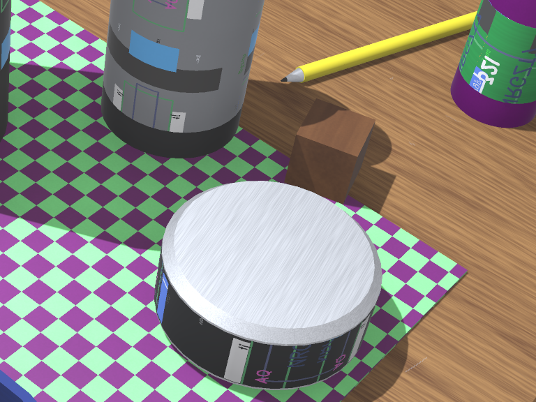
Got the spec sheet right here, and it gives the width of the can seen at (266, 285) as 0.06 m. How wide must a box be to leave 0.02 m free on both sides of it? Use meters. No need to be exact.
0.1 m.

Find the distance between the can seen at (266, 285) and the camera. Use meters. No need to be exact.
Approx. 0.34 m.

